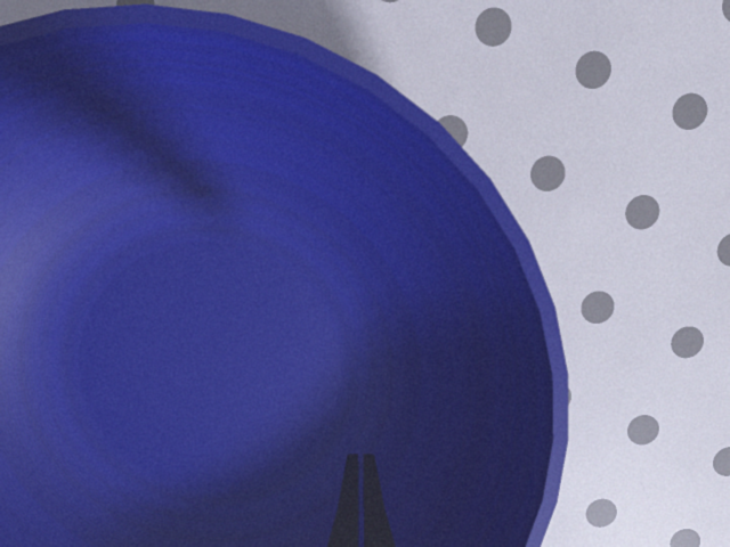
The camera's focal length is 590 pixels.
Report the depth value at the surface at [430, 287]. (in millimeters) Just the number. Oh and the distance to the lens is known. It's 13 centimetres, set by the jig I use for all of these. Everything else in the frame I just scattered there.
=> 130
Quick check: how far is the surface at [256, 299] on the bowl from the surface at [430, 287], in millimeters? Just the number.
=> 43
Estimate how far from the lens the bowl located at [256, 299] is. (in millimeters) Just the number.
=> 143
